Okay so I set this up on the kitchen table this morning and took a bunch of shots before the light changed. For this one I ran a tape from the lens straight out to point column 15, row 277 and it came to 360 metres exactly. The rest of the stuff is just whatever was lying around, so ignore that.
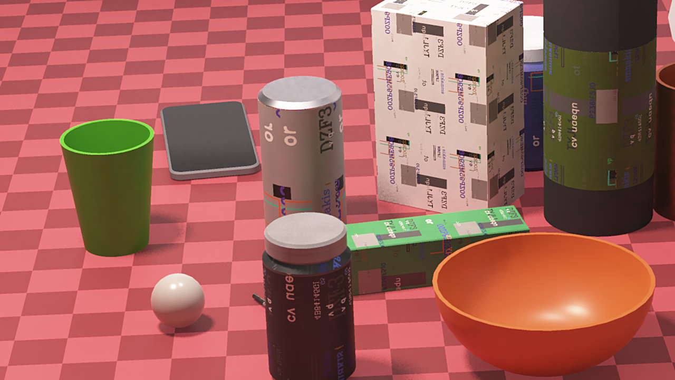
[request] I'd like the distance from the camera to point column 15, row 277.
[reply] 360 metres can't be right. It looks like about 1.65 metres.
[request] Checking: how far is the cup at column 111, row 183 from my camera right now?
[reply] About 1.64 metres.
